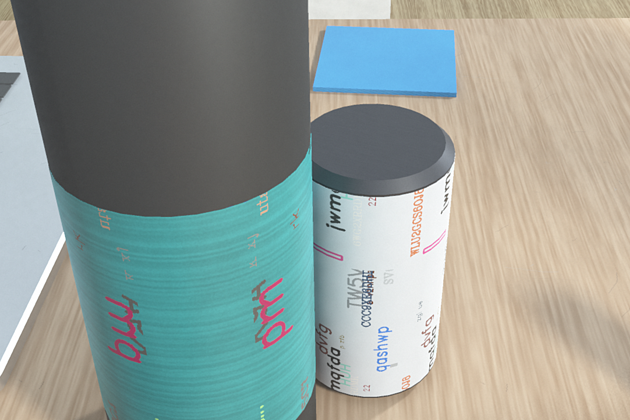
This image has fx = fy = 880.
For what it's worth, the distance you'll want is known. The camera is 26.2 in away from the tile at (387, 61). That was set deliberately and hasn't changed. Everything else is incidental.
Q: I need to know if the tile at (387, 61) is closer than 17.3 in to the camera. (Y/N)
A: N
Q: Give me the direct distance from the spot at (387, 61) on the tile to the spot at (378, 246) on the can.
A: It comes to 13.5 in.
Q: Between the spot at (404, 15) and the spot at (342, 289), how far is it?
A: It comes to 85.6 in.
